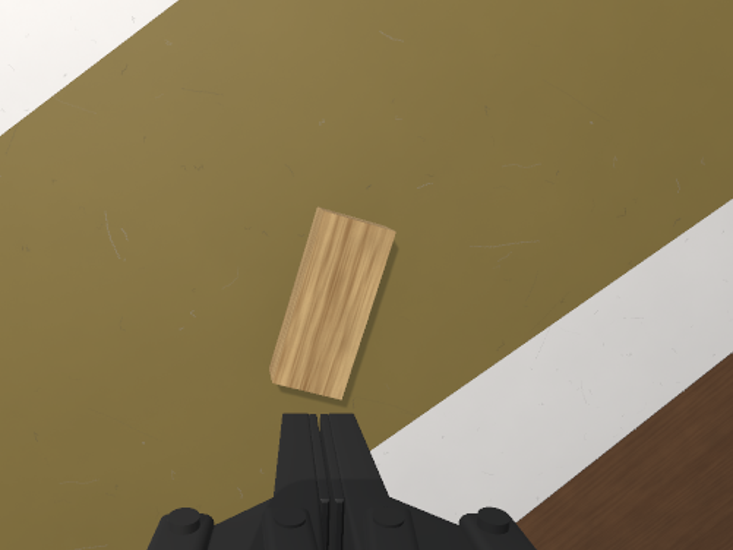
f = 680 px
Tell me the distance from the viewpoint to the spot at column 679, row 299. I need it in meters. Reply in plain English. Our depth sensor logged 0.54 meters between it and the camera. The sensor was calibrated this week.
The distance between the lens and the spot at column 679, row 299 is 0.54 meters.
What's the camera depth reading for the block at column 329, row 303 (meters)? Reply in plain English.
The distance from the camera to the block at column 329, row 303 is 0.45 meters.
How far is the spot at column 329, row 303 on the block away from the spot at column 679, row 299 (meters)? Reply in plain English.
A string stretched from the spot at column 329, row 303 on the block to the spot at column 679, row 299 would measure 0.27 meters.
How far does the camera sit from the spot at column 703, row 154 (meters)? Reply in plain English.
The distance from the camera to the spot at column 703, row 154 is 0.52 meters.
